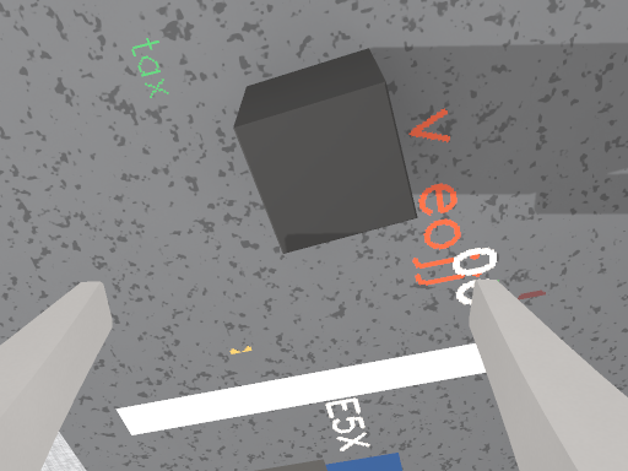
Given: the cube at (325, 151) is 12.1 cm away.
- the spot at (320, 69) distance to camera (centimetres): 13.9
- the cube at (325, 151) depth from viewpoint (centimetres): 12.1
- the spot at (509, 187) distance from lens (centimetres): 16.5
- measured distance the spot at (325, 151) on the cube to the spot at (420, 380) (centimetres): 11.8
